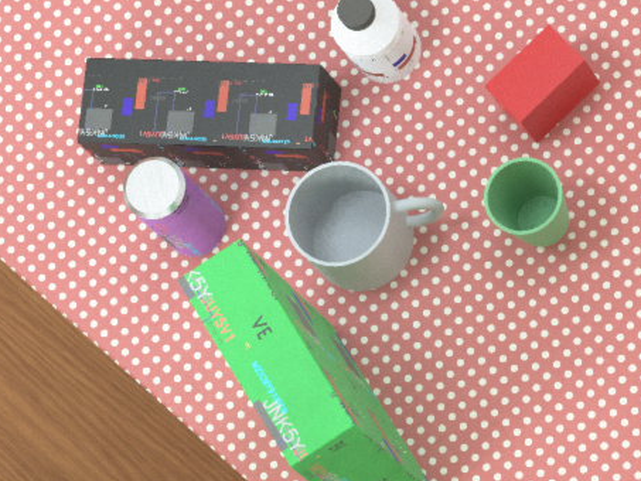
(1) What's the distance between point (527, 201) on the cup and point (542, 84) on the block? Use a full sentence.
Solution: In the real scene, point (527, 201) on the cup and point (542, 84) on the block are separated by 0.11 m, point to point.
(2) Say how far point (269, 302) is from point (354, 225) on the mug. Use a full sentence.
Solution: As the crow flies, point (354, 225) on the mug to point (269, 302) is 0.32 m.
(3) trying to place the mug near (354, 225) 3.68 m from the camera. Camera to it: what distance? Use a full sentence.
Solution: Seen from the camera, the mug near (354, 225) lies at a depth of 3.95 m.
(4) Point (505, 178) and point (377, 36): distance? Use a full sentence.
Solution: A straight line from point (505, 178) to point (377, 36) would be 0.16 m long.
